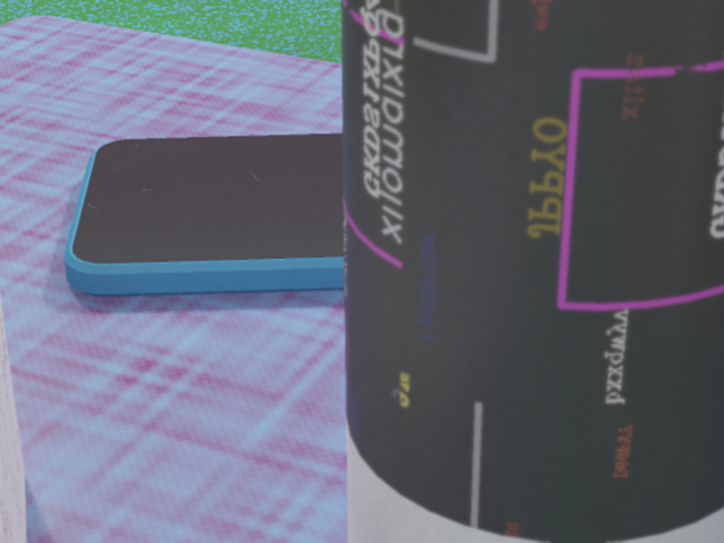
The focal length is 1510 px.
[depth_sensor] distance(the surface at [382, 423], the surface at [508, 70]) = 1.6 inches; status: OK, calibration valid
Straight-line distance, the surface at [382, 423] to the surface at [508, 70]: 1.6 inches.
